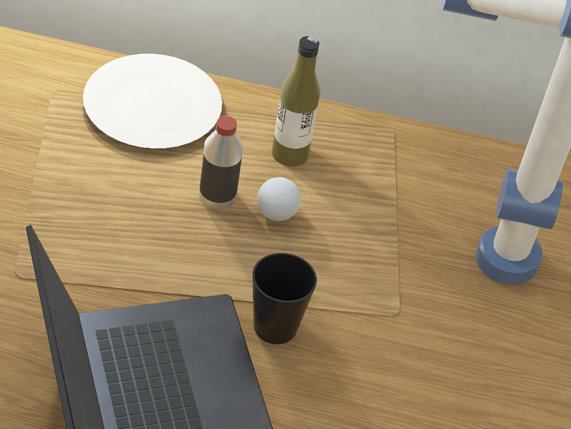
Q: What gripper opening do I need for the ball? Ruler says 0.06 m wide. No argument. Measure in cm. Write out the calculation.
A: True size ~ 6.0 cm (your figure)
No estimate is needed, so the answer is 6.0 cm.
